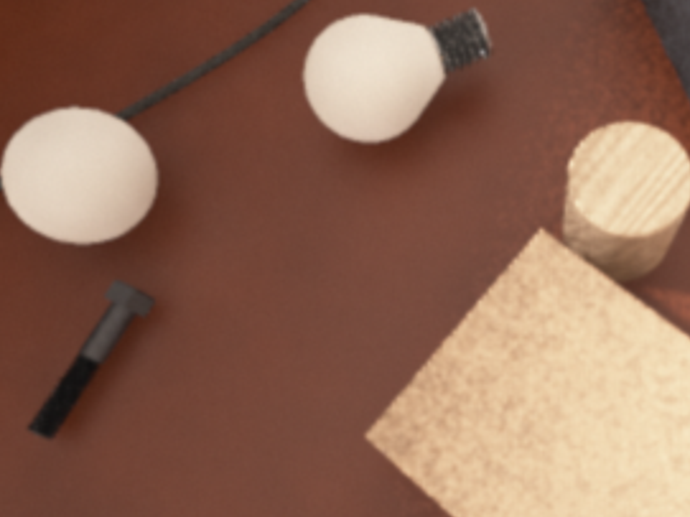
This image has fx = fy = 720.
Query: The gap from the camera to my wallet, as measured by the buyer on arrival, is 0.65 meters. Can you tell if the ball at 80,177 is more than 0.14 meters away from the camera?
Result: Yep.
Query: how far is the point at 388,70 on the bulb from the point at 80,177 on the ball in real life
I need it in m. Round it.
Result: 0.09
